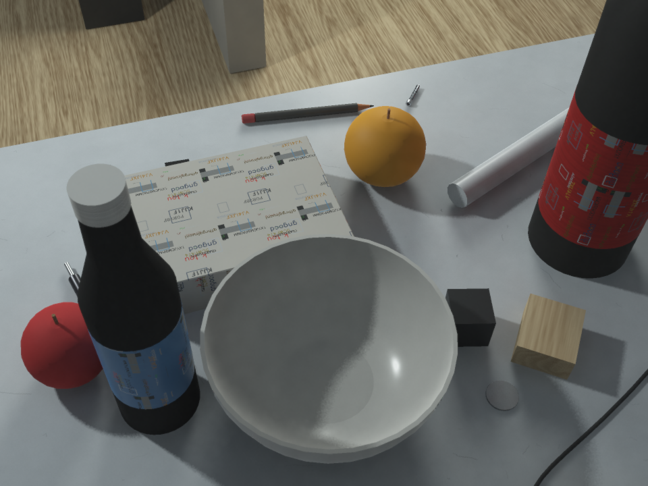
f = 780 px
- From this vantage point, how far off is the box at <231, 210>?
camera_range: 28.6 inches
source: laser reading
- Along the camera's viewing axis, the box at <231, 210> is 28.6 inches out.
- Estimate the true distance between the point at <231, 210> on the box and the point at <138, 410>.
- The direct distance between the point at <231, 210> on the box and the point at <138, 410> works out to 8.3 inches.
